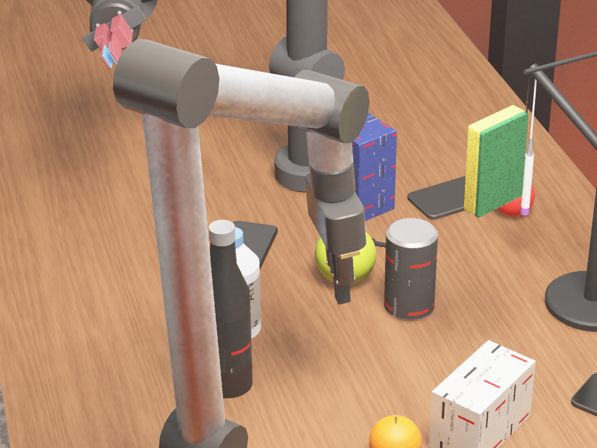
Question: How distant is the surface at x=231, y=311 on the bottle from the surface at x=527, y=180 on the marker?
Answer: 0.47 metres

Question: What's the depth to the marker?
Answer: 2.05 metres, roughly.

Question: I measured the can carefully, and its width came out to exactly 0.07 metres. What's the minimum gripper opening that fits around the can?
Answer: No need to estimate: it's 0.07 metres.

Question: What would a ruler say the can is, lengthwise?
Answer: 0.14 metres end to end.

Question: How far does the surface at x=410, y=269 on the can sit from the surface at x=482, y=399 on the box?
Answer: Straight line: 0.29 metres.

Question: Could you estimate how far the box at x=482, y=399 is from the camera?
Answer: Depth: 1.89 metres.

